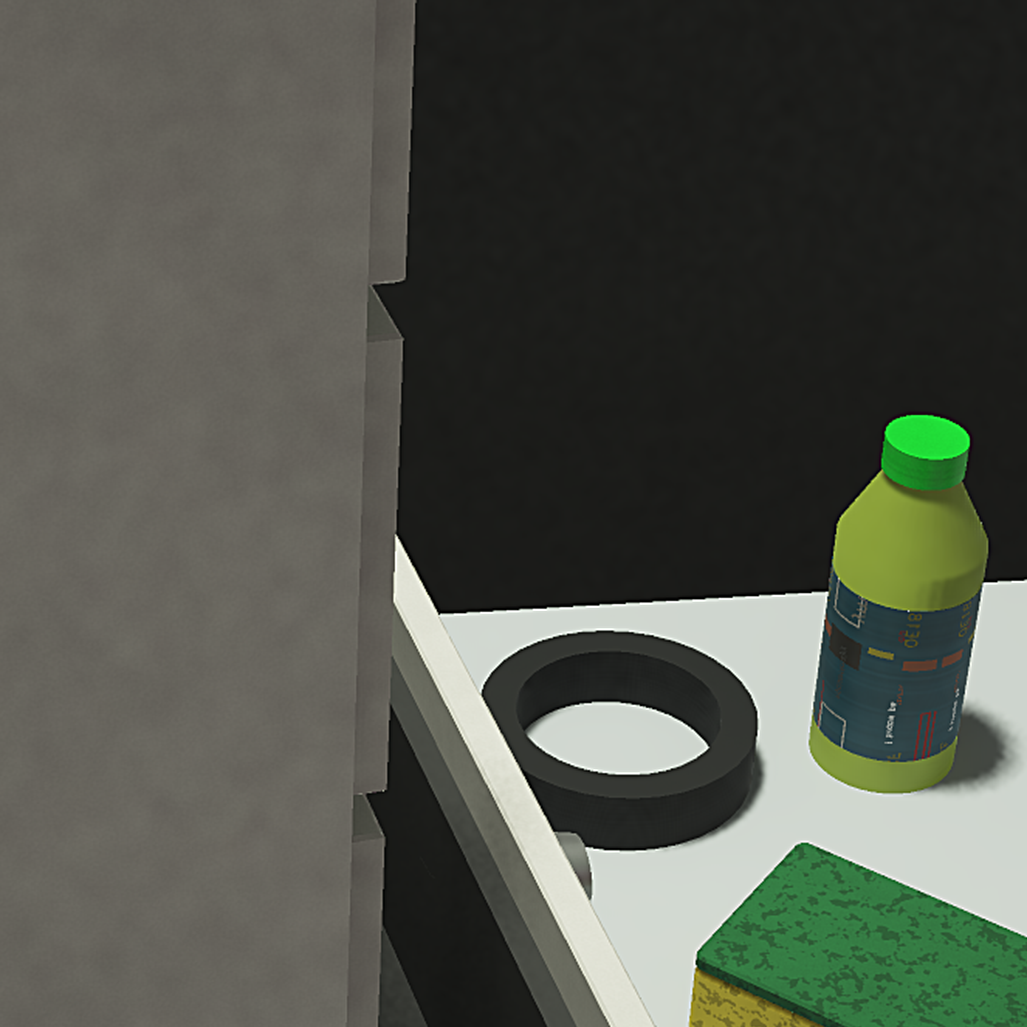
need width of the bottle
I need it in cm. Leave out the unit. 5.4
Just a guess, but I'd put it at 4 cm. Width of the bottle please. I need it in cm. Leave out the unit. 5.4
